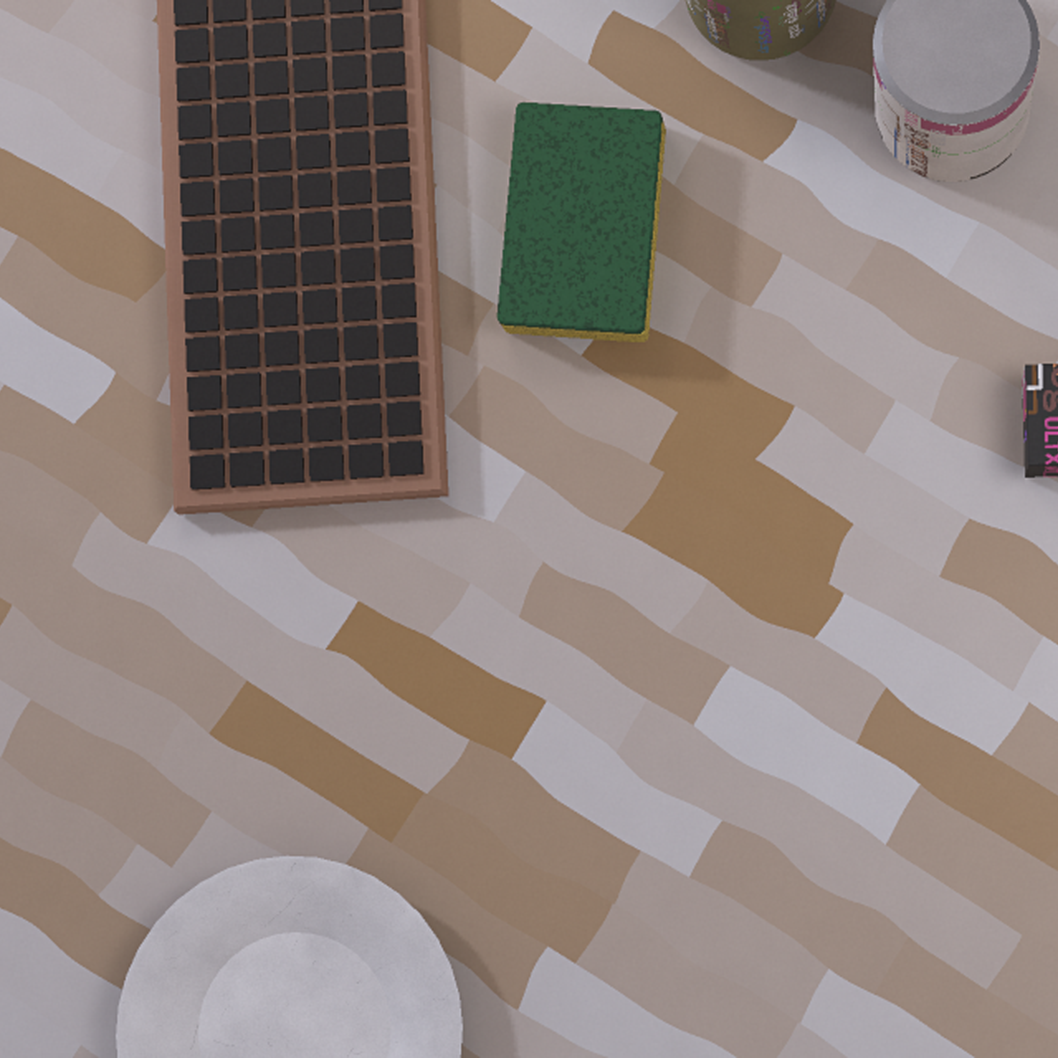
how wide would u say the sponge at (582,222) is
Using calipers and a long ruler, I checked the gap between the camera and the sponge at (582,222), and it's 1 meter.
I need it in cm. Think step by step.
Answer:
Depth = 100.0 cm, as given
Opposite edges: (507, 215), (657, 228)
Size in the image = √((657 - 507)² + (228 - 215)²) = 151 px
Focal length ≈ 2920 px
True size = depth × size in the image / focal length = 100.0 × 151 / 2920 = 5.2 cm
